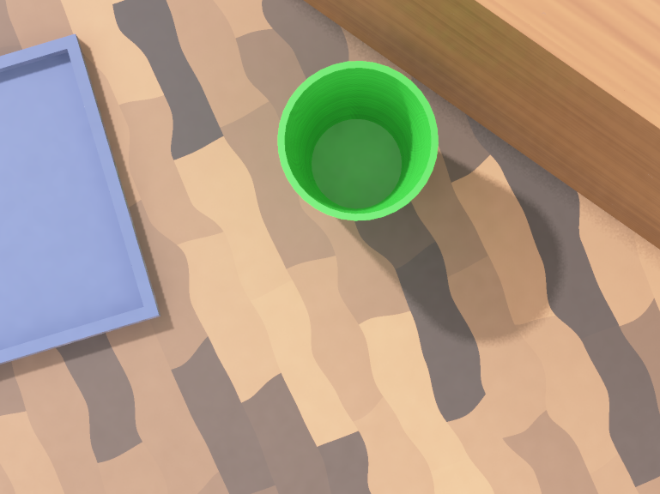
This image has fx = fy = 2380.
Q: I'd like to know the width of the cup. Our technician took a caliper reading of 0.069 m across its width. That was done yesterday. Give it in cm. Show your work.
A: Physical span ≈ 6.9 cm (from the question)
There's nothing to calculate: the width is 6.9 cm.
